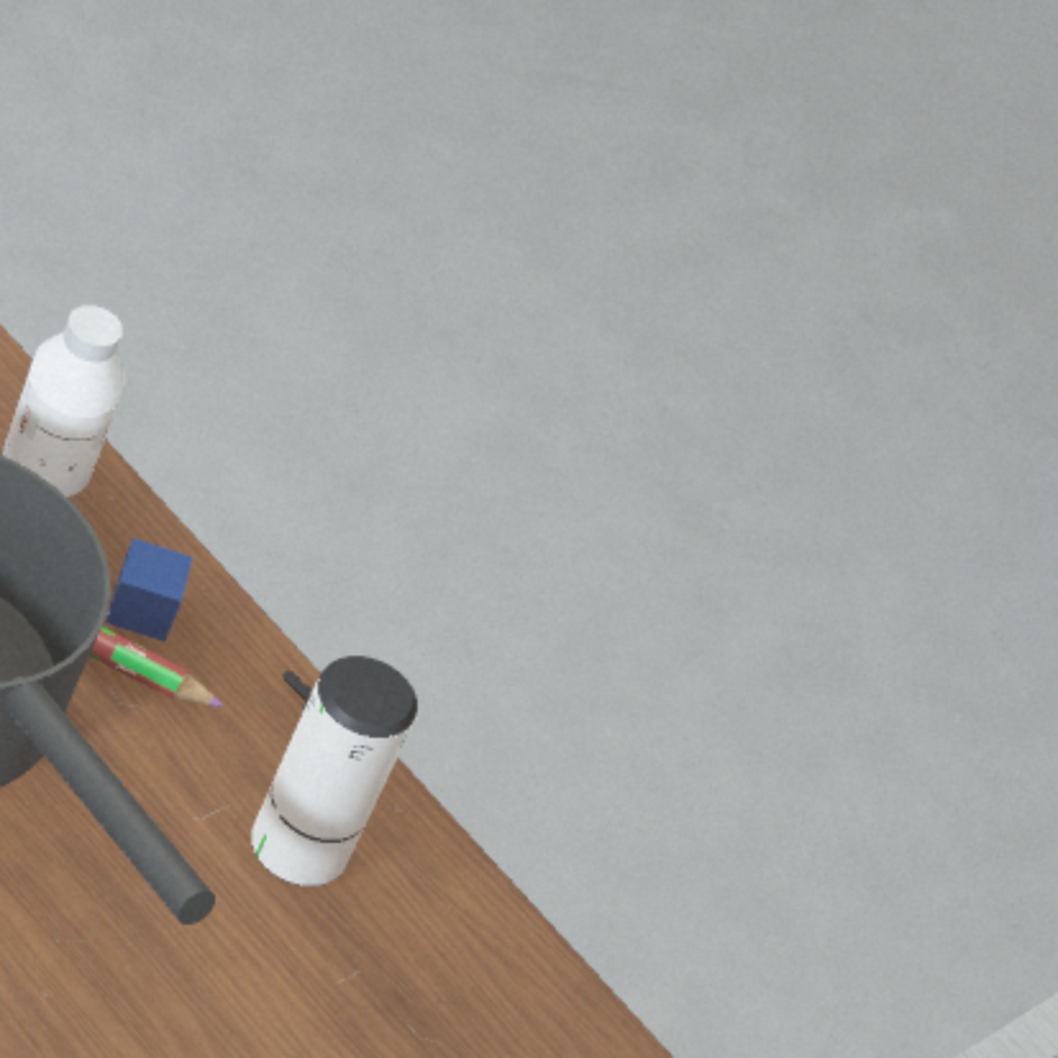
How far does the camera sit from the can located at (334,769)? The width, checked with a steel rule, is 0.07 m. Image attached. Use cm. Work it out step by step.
Physical span ~ 7.0 cm (your figure)
Edge pixels: (288, 750), (381, 793)
Apparent span = sqrt((381 - 288)**2 + (793 - 750)**2) = 102 px
Focal length ~ 4490 px
Distance = focal length * physical span / apparent span = 4490 * 7.0 / 102 = 308.1 cm
